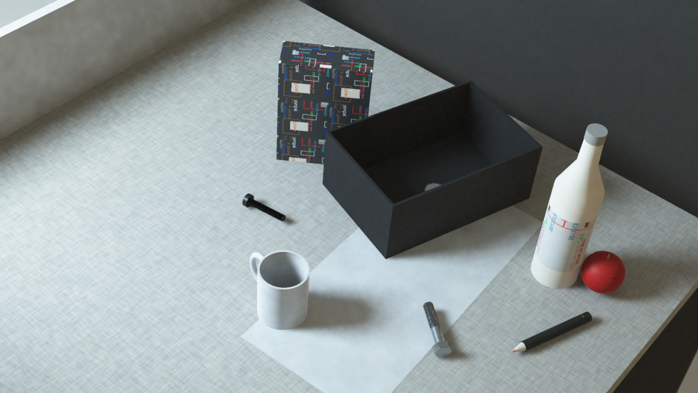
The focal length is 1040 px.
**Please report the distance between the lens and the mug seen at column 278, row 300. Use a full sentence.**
The camera is separated from the mug seen at column 278, row 300 by 1.51 m.

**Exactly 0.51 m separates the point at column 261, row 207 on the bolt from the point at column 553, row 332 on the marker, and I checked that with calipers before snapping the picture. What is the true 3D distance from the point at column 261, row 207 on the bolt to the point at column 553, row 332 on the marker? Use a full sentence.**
The 3D distance between the point at column 261, row 207 on the bolt and the point at column 553, row 332 on the marker comes to 0.51 m.

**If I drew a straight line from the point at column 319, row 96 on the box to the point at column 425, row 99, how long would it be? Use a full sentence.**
A straight line from the point at column 319, row 96 on the box to the point at column 425, row 99 would be 0.19 m long.

